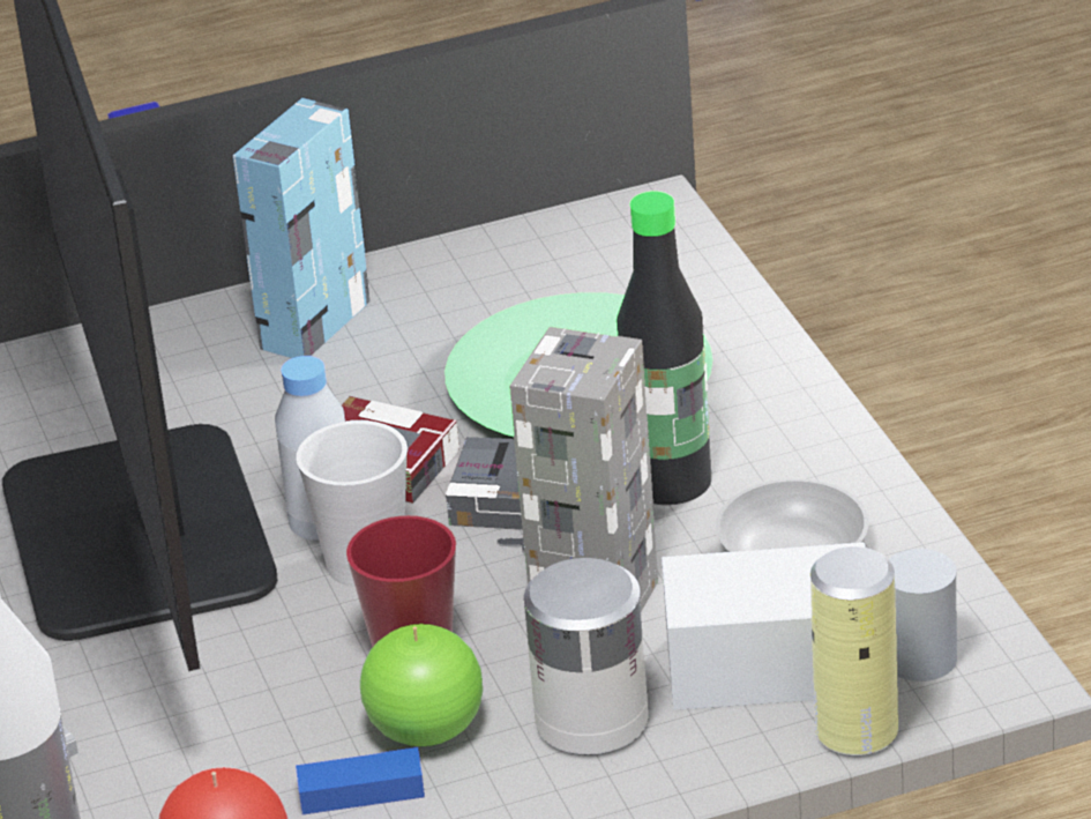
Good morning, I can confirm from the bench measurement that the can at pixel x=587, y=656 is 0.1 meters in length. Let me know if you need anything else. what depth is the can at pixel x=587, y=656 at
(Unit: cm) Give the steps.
Actual size = 10.0 cm (from the question)
Edge pixels: (579, 558), (593, 755)
Size in pixels = sqrt((593 - 579)^2 + (755 - 558)^2) = 197 px
Focal length: about 3720 px
Distance from the camera = focal length * actual size / size in pixels = 3720 * 10.0 / 197 = 188.8 cm
